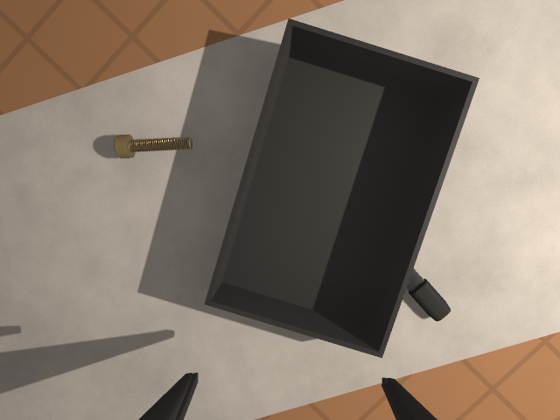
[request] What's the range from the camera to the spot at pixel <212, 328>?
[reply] 25.4cm
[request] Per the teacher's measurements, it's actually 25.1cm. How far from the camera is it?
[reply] 25.1cm
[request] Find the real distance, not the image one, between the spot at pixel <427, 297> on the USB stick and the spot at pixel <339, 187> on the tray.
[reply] 9.2cm
